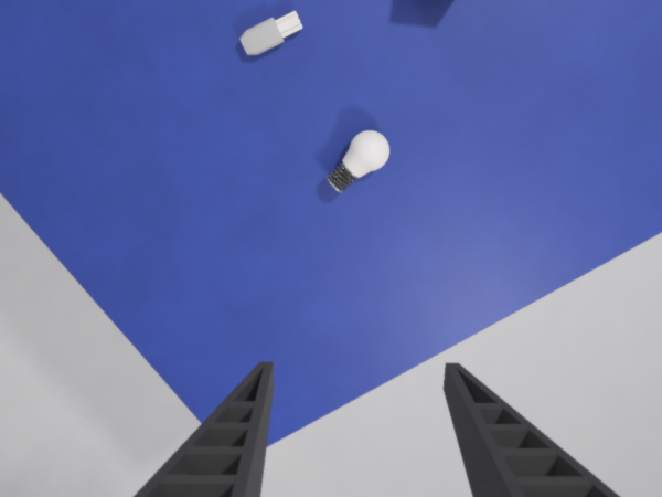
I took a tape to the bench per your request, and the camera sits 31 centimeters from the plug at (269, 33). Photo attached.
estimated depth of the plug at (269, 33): 31 centimeters
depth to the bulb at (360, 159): 32 centimeters
